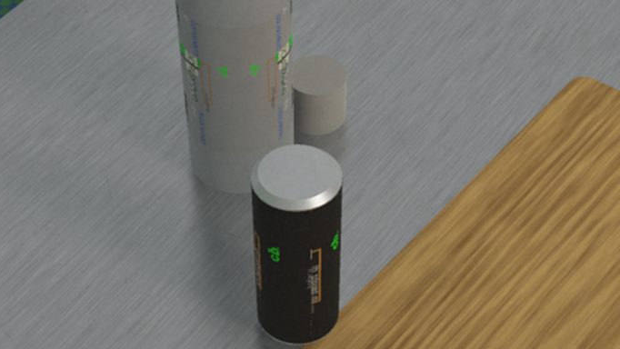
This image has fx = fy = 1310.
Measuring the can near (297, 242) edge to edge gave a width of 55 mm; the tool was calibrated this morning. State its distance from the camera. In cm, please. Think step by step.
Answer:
Physical size ~ 5.5 cm (as stated)
Edge pixels: (254, 244), (340, 244)
Size in the image = 340 - 254 = 86 px
Depth = focal length * physical size / size in the image = 1310 * 5.5 / 86 = 83.8 cm
